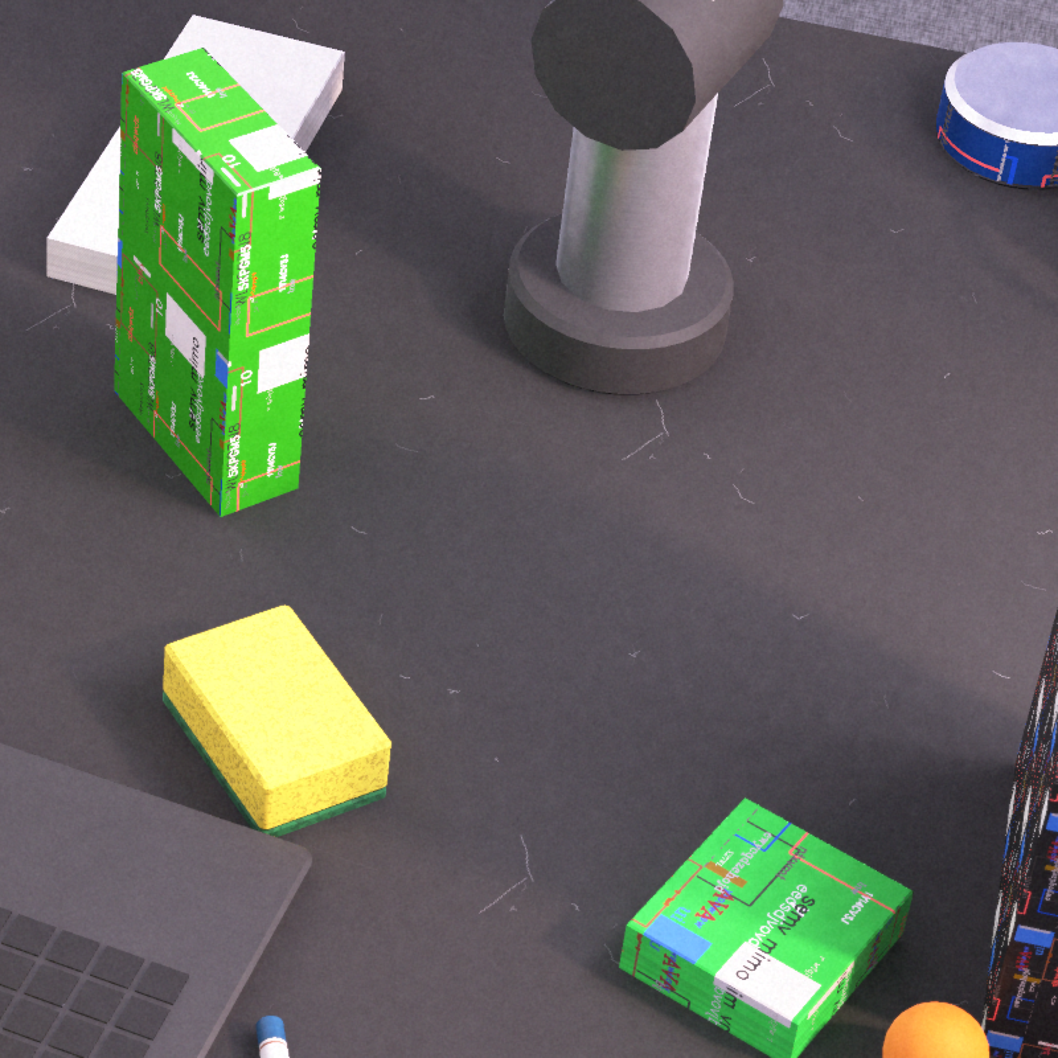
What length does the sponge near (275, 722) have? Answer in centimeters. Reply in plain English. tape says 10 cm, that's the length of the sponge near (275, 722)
The answer is 10 cm.
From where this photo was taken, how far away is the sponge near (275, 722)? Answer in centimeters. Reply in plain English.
155 cm from the camera.
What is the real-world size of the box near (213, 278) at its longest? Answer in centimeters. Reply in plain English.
It's 21 cm long.
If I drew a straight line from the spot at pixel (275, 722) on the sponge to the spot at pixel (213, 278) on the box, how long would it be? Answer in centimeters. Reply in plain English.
I get 21 cm.
